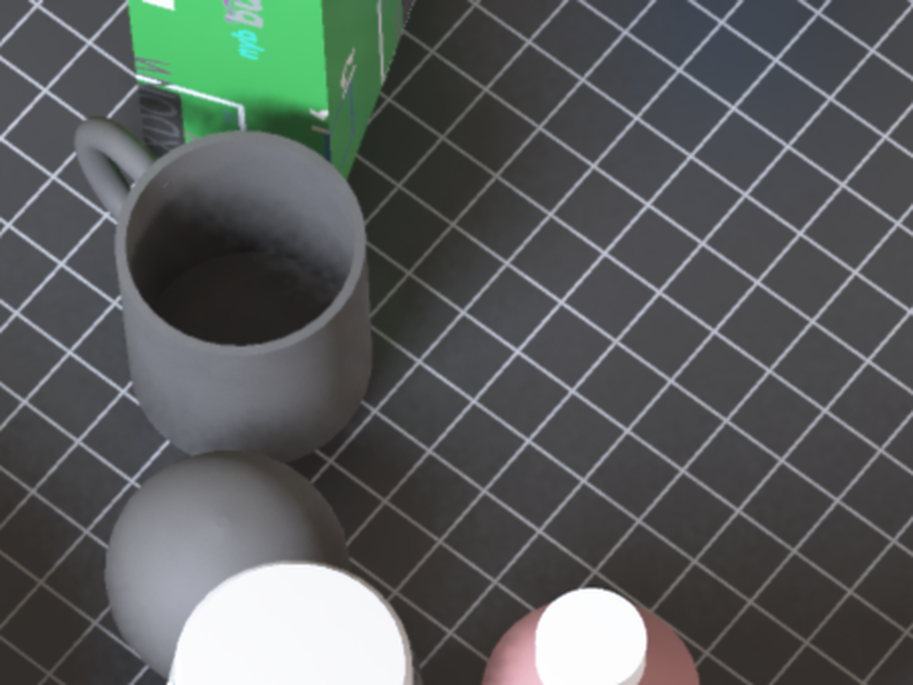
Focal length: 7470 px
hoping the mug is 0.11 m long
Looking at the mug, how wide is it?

Looks like 0.07 m.

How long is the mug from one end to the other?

around 0.1 m

